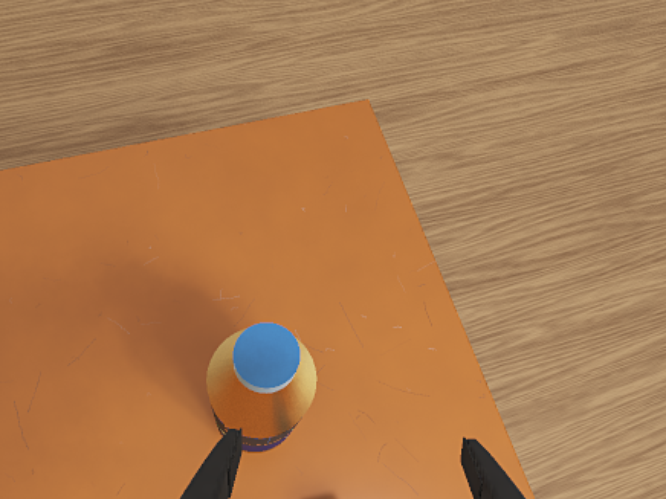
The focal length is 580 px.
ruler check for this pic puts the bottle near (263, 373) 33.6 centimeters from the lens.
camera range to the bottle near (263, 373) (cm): 33.6
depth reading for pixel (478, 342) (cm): 149
